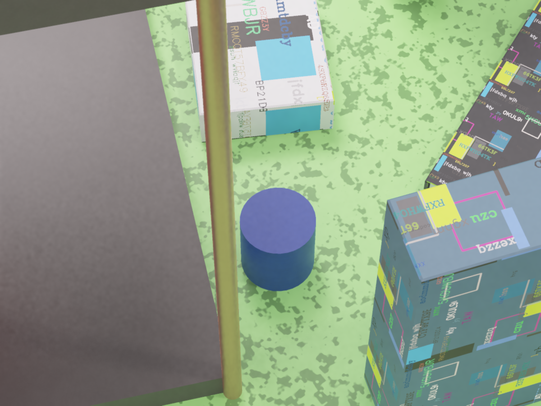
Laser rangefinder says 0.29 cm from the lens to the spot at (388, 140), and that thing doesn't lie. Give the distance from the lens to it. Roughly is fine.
That 0.29 cm doesn't fit this picture. I'd estimate 80 cm.
